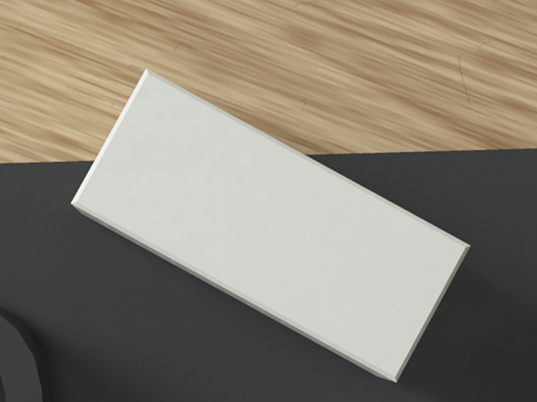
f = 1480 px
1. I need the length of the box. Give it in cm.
6.9
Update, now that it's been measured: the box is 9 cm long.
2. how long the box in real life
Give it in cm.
9
